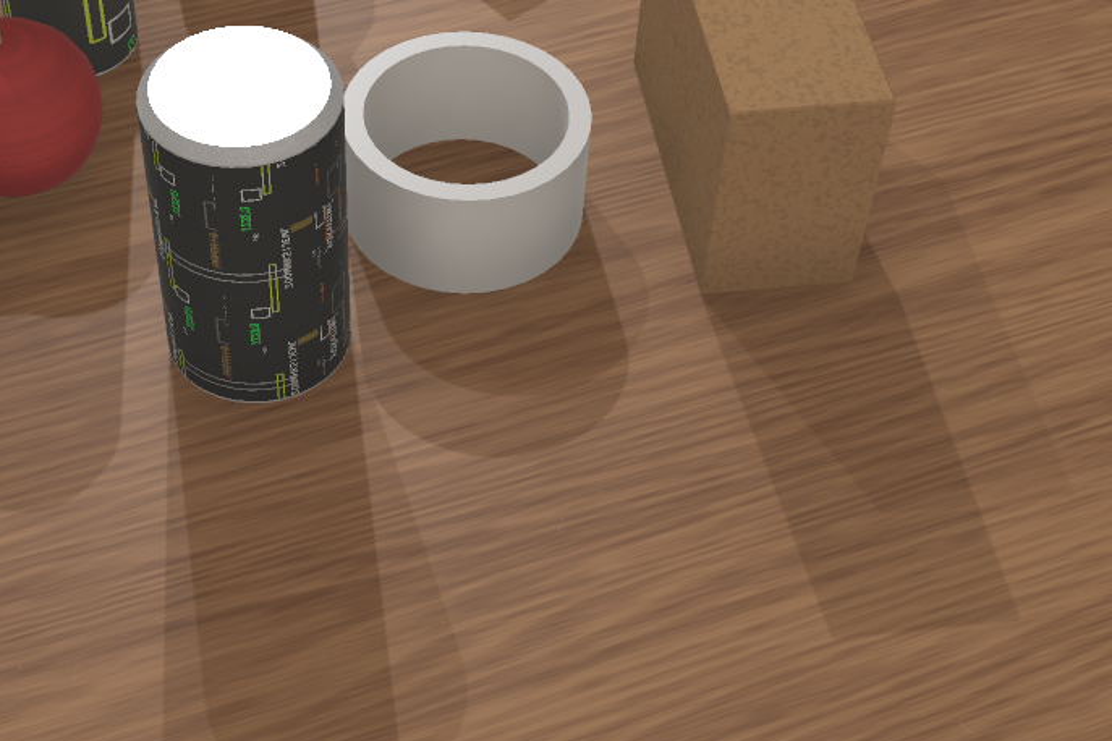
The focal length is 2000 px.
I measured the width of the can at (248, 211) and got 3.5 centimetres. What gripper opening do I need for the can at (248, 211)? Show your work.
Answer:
Physical size = 3.5 cm (as stated)
Answer: 3.5 cm
